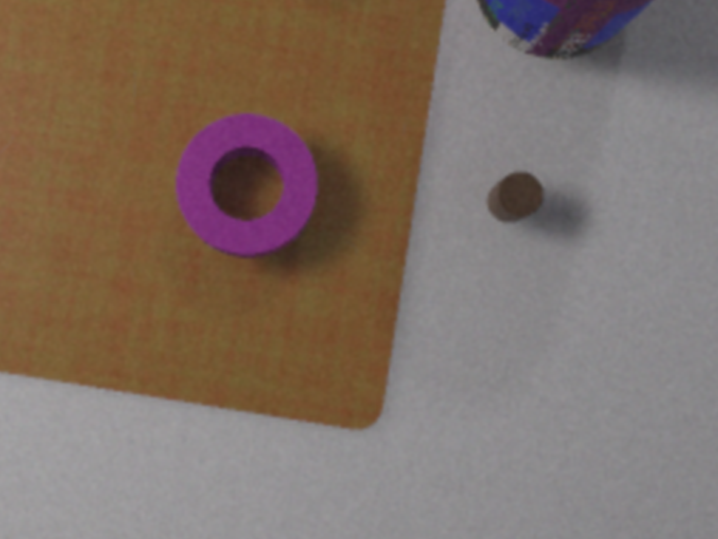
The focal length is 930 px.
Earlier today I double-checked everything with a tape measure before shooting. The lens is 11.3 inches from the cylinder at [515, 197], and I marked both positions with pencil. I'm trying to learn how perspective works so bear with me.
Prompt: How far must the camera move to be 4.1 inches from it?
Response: 7.2 inches

